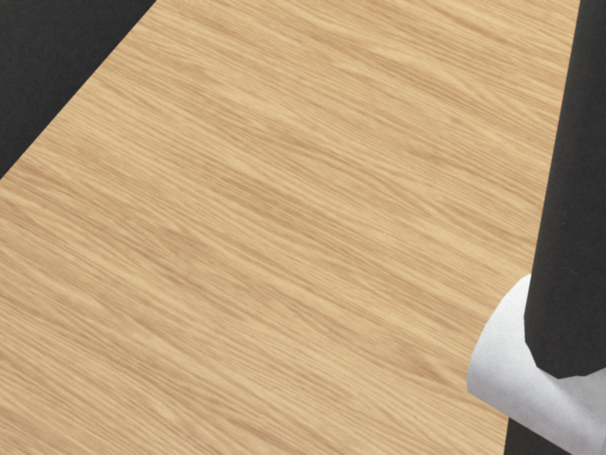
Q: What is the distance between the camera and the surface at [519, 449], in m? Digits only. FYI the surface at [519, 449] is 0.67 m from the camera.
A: 0.67
